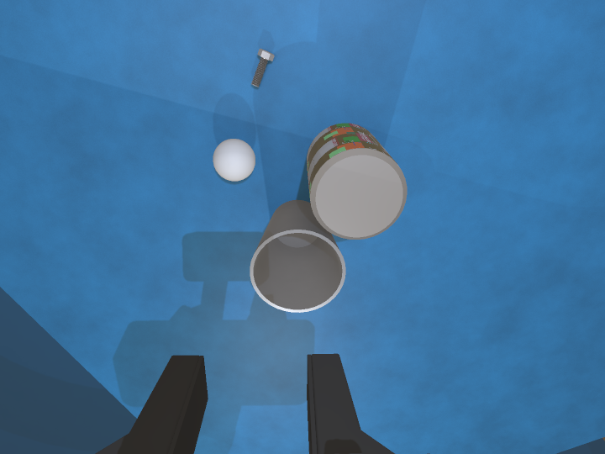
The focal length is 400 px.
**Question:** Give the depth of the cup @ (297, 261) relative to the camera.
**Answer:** Approximately 416 millimeters

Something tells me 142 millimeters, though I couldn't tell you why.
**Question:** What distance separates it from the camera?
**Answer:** Approximately 416 millimeters

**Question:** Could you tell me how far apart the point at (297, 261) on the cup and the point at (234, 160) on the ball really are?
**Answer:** Approximately 124 millimeters

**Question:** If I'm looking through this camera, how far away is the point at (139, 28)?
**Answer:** Approximately 349 millimeters

